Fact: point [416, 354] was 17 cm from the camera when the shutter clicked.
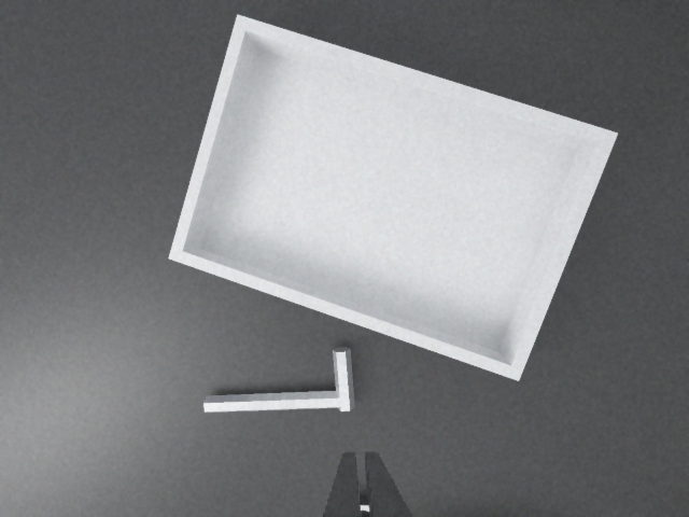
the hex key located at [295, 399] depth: 17 cm.
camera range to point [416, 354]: 17 cm.
